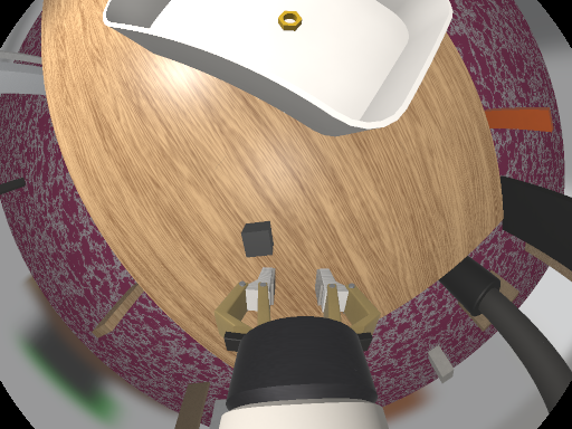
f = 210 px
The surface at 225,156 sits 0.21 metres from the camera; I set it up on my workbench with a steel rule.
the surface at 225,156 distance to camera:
0.21 metres.
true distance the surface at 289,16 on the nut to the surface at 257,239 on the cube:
0.253 metres.
